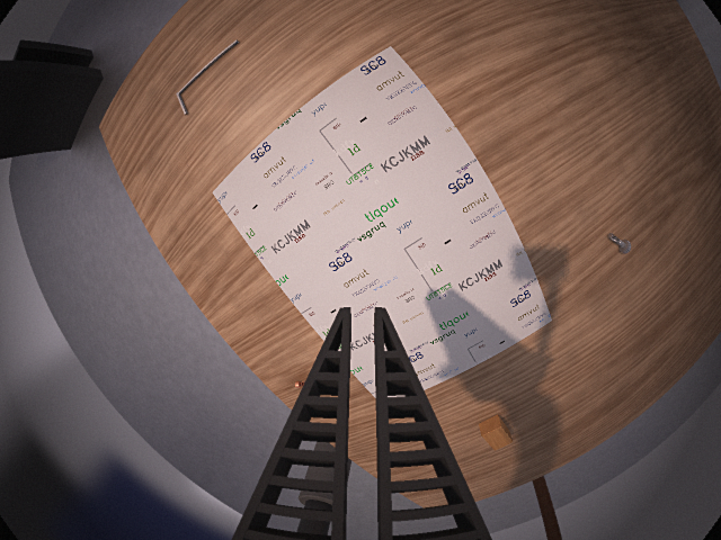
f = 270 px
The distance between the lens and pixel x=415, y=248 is 223 millimeters.
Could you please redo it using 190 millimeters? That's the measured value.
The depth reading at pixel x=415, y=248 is 190 millimeters.
